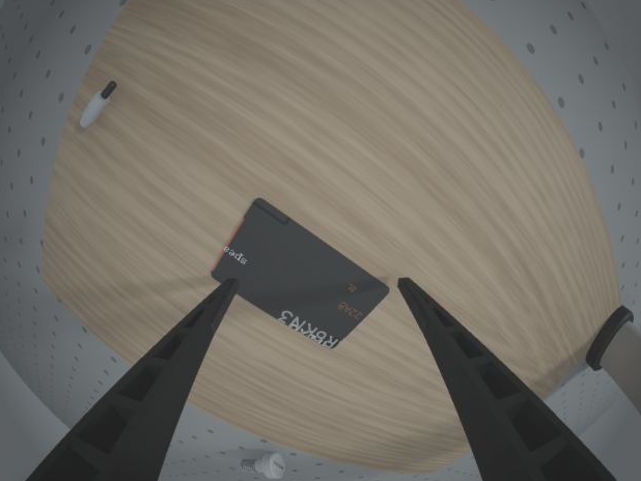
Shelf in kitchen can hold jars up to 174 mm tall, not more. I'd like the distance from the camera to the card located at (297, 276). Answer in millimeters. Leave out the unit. 133
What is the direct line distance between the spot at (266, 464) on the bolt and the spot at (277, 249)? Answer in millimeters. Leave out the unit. 225
